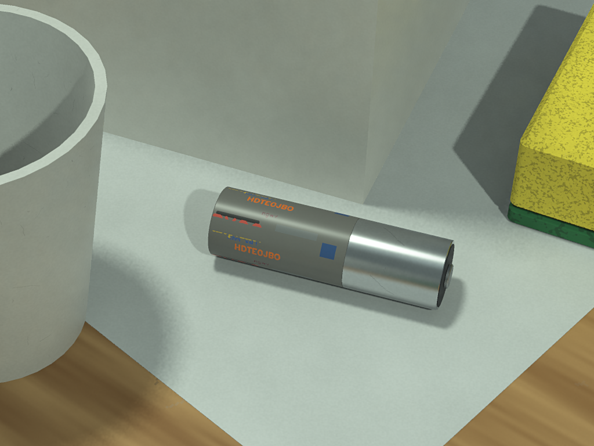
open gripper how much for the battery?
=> 2 cm
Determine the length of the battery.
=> I'd say 7.2 cm.
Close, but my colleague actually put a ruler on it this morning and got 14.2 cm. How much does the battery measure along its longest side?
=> 14.2 cm.
